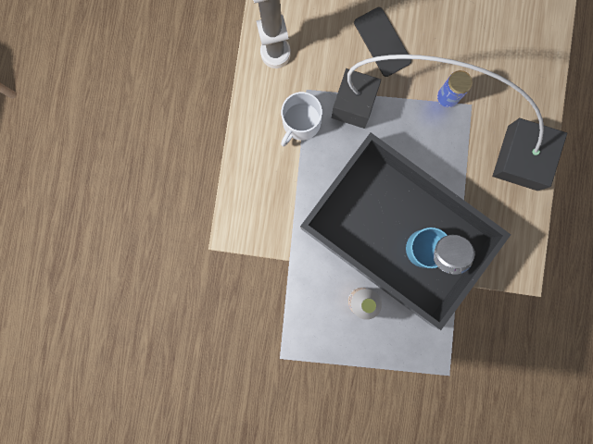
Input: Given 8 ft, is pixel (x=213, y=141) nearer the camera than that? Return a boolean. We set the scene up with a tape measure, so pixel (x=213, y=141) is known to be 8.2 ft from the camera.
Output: false
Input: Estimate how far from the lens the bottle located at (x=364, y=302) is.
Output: approximately 4.8 ft
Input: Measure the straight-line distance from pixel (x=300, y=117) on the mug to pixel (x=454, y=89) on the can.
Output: approximately 1.2 ft
